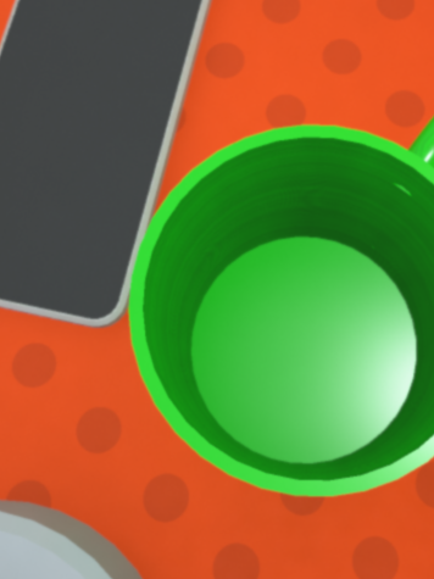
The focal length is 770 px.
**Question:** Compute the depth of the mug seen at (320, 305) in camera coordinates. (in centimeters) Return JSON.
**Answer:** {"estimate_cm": 25.8}

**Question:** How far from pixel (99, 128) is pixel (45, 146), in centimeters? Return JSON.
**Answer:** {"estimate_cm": 1.9}

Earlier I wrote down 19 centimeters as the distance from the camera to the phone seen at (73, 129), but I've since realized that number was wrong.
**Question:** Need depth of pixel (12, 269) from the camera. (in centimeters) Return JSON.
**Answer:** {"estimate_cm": 26.5}

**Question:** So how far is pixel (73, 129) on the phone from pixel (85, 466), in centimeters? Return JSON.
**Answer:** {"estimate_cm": 11.4}

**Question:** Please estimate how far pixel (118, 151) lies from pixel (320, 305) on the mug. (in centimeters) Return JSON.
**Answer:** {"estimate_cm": 8.8}

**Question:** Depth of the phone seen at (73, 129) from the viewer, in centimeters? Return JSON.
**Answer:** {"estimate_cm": 27.2}

